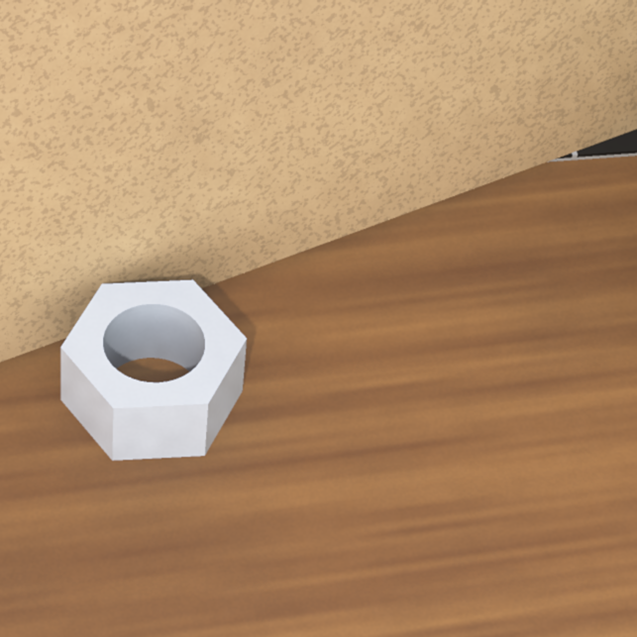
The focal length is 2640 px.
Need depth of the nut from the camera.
538 millimeters
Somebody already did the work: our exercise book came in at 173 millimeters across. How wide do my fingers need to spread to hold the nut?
36 millimeters
